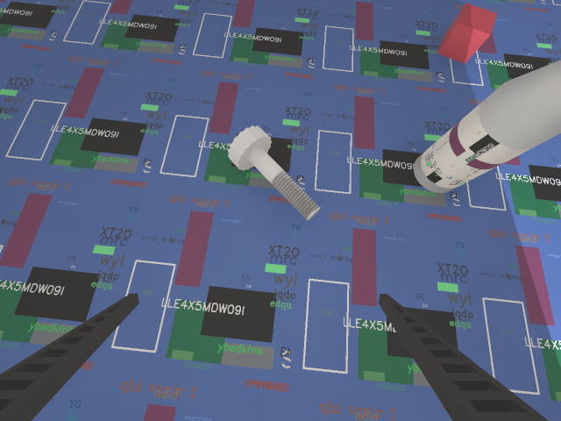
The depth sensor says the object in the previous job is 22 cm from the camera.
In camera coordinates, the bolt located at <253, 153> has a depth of 24.9 cm.
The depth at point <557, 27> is 36.3 cm.
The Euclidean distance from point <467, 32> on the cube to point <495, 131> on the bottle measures 21.9 cm.
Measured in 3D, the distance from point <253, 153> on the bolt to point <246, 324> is 17.2 cm.
